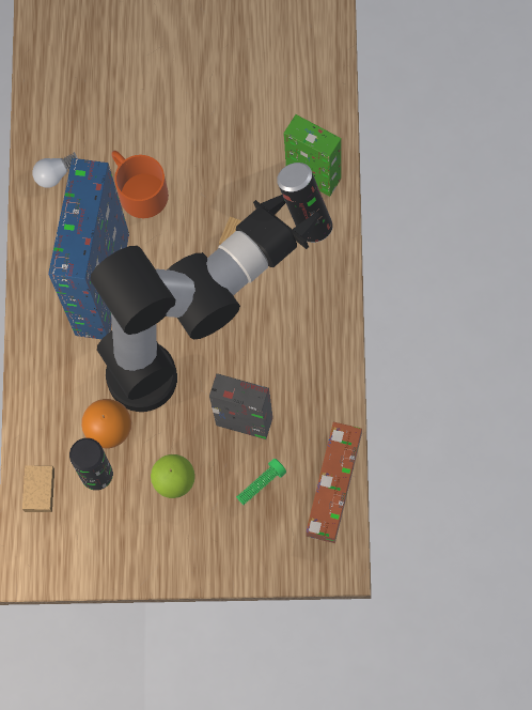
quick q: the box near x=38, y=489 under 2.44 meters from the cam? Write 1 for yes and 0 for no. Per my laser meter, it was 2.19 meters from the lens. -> 1
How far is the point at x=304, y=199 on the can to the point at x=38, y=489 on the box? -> 0.48 meters
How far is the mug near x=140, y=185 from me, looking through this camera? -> 2.32 meters
